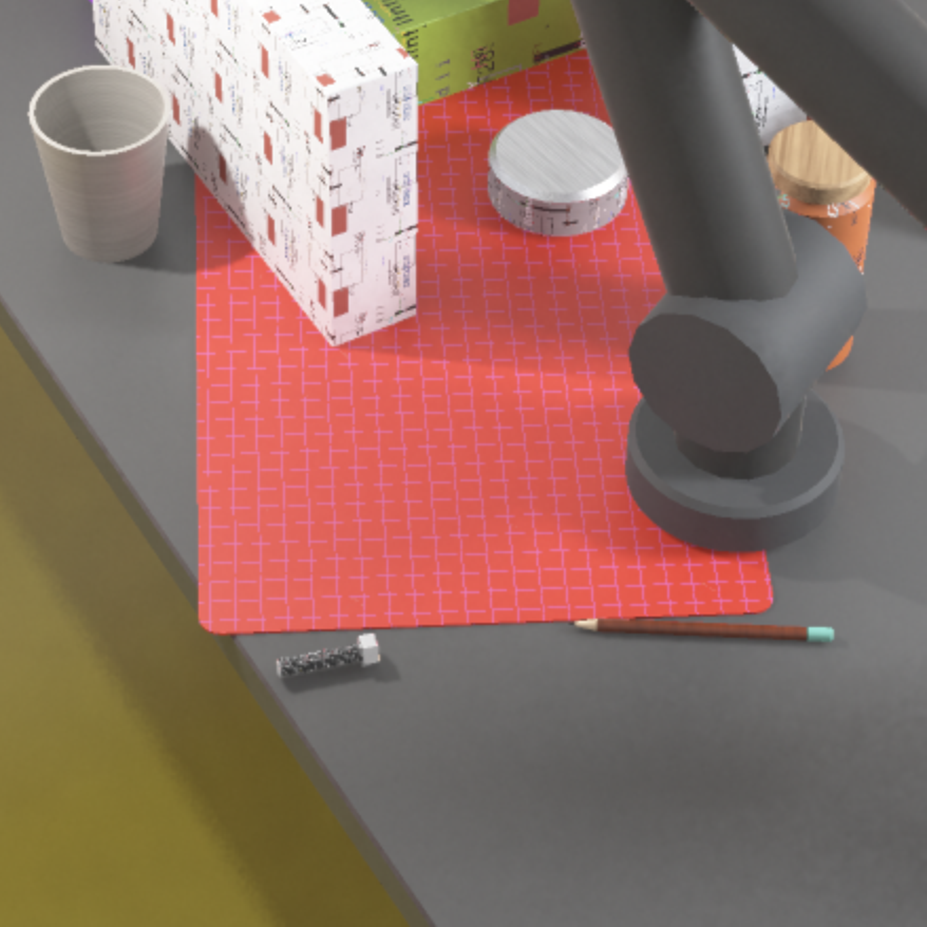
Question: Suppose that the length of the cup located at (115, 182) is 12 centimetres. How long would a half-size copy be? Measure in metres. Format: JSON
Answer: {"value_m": 0.06}

